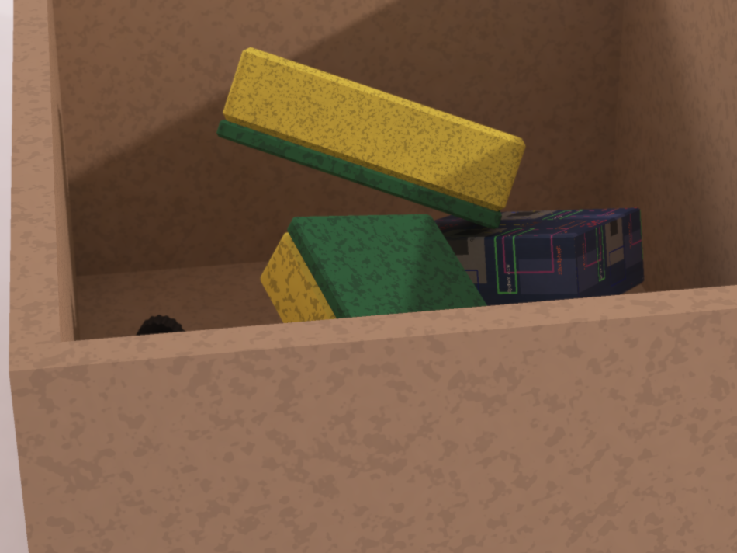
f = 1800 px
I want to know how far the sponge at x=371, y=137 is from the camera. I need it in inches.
23.8 inches
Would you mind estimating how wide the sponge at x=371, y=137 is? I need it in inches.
1.2 inches
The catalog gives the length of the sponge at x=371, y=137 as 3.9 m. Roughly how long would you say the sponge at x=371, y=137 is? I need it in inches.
About 3.9 inches, going by the photo. Is 3.9 m a typo?
